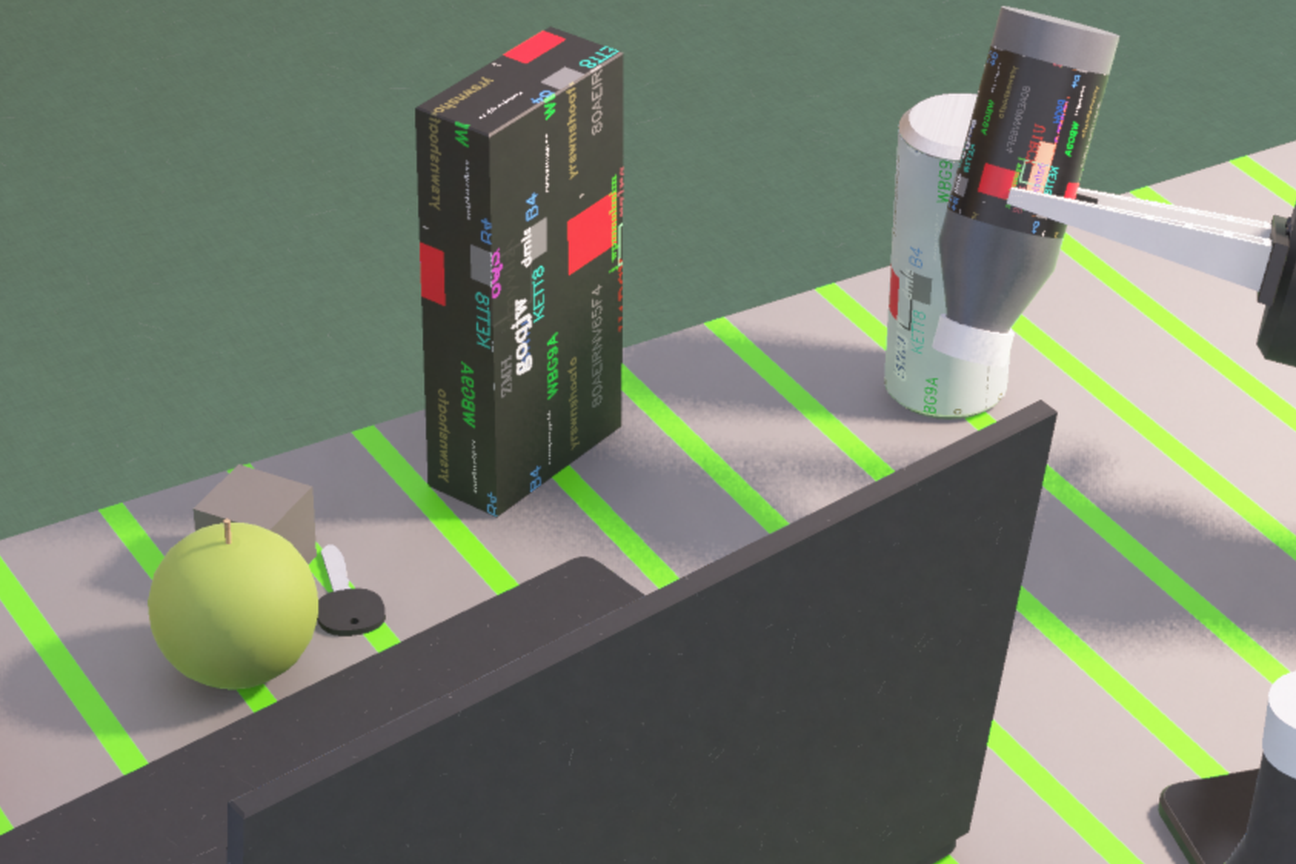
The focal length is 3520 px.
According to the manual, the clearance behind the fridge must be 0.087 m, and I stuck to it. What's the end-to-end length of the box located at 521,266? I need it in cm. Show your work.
Depth ~ 143.2 cm
Endpoints: (519, 45), (519, 500)
Apparent size = 500 - 45 = 455 px
Physical size = depth * apparent size / focal length = 143.2 * 455 / 3520 = 18.5 cm
